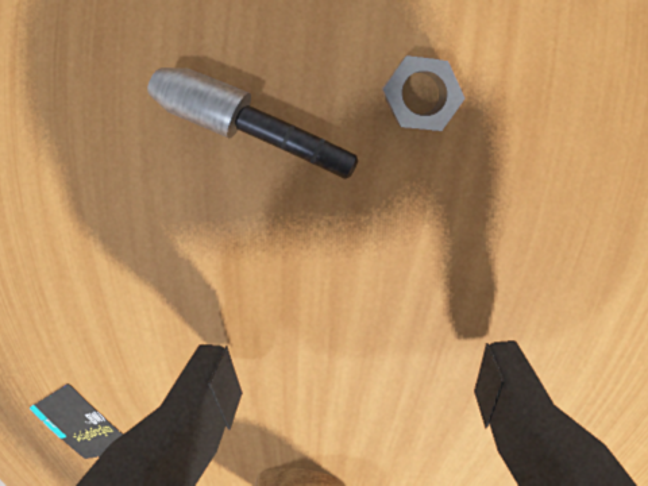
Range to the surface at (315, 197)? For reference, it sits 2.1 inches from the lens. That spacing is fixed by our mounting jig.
I'll go with the given 2.1 inches.
